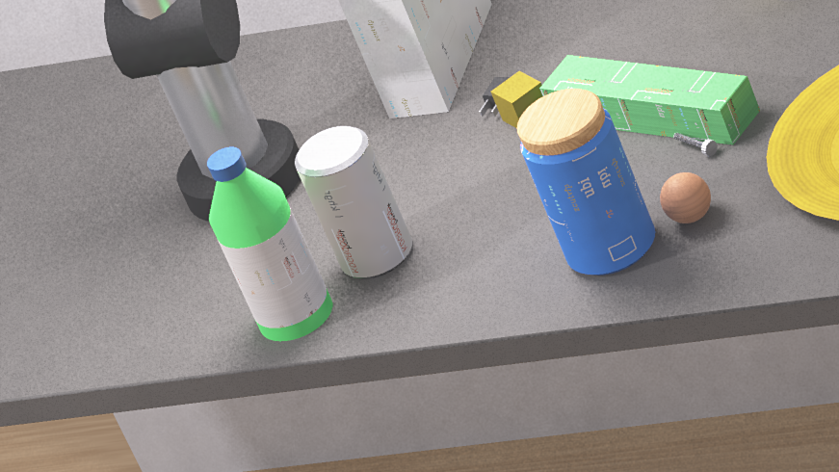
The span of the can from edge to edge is 0.2 feet.
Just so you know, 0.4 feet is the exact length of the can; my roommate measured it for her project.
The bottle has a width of 0.2 feet.
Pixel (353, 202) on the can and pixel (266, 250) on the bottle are 0.3 feet apart.
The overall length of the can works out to 0.4 feet.
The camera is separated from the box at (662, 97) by 11.8 feet.
